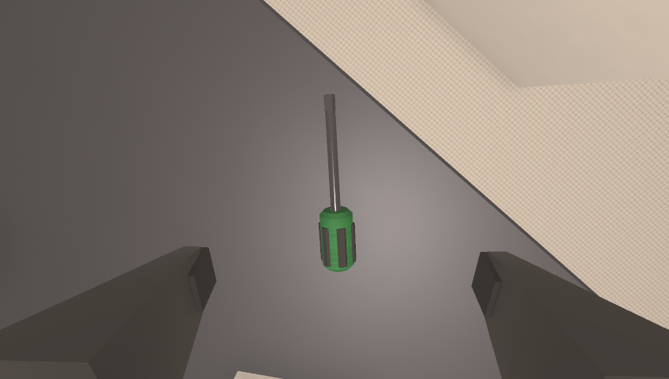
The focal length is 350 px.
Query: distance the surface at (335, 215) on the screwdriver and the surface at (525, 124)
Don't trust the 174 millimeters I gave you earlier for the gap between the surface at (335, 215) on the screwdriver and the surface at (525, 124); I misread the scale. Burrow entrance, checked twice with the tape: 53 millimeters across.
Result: It comes to 965 millimeters.
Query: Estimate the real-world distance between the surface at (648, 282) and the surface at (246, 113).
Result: Around 1369 millimeters, point to point.
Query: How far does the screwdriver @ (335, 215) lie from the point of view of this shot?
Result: Around 235 millimeters.
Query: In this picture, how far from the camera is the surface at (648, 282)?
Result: 1078 millimeters.
